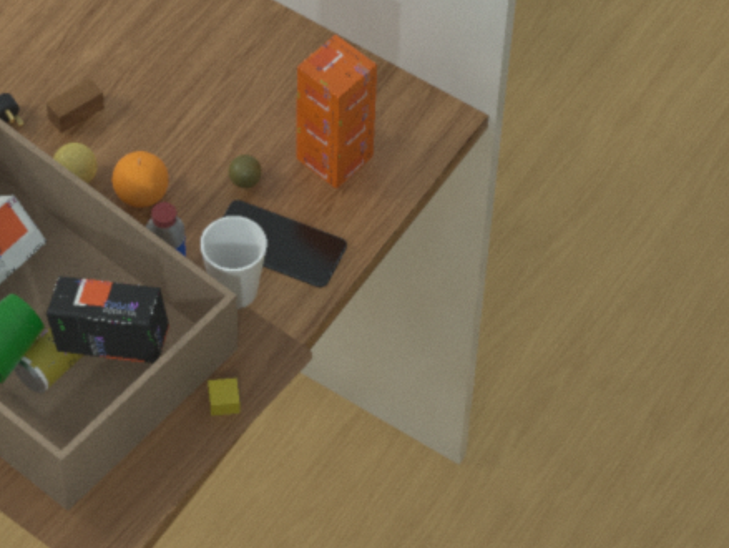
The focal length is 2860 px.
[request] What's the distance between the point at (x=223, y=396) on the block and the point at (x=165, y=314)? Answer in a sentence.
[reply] The 3D distance between the point at (x=223, y=396) on the block and the point at (x=165, y=314) comes to 0.12 metres.
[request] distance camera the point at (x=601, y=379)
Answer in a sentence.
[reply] The z-distance from the camera to the point at (x=601, y=379) is 4.55 metres.
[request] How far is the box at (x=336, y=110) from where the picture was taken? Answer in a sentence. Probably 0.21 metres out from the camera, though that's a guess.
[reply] Seen from the camera, the box at (x=336, y=110) lies at a depth of 3.5 metres.
